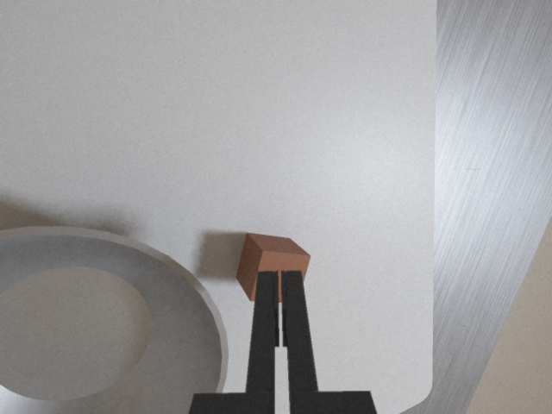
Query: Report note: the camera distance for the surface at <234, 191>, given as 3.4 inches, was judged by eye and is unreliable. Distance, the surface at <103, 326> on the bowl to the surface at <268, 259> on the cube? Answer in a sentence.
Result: It's about 3.4 inches.
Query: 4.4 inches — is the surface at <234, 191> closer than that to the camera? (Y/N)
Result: N.
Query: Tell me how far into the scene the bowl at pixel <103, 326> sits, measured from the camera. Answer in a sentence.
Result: The camera is 6.5 inches from the bowl at pixel <103, 326>.
